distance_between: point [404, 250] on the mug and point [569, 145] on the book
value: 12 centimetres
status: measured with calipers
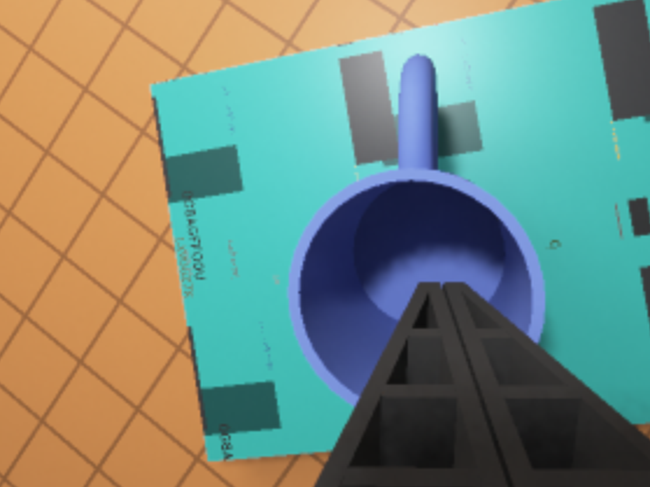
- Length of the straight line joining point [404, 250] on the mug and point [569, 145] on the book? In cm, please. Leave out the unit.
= 12
